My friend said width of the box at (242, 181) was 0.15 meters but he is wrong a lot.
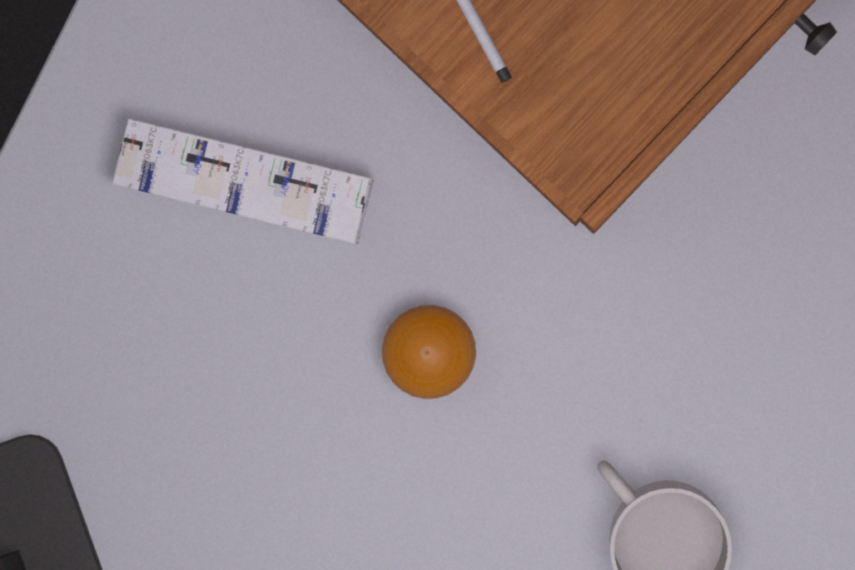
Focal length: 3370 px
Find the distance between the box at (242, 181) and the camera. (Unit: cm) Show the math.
Physical span ≈ 5.1 cm
Edge pixels: (234, 214), (250, 149)
Apparent span = √((250 - 234)² + (214 - 149)²) = 67 px
Distance = focal length × physical span / apparent span = 3370 × 5.1 / 67 = 256.5 cm
